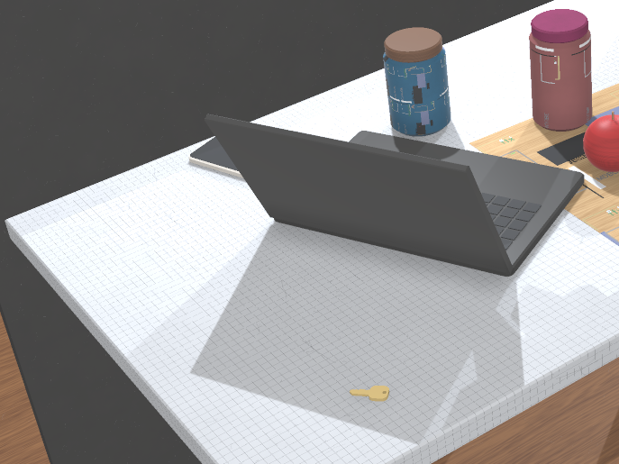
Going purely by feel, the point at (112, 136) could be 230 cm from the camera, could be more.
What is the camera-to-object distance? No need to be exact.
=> It's roughly 178 cm from the lens.
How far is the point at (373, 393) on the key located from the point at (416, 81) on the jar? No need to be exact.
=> That's roughly 49 cm.
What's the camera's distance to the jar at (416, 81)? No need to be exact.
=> 158 cm, roughly.
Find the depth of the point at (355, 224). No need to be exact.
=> About 142 cm from the camera.
